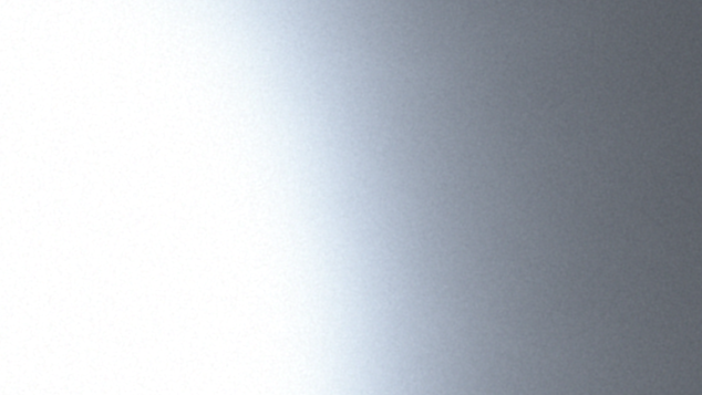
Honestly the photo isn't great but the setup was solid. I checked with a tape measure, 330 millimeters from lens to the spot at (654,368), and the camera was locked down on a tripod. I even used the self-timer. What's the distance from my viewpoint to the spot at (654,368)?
330 millimeters
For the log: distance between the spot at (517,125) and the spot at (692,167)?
25 millimeters
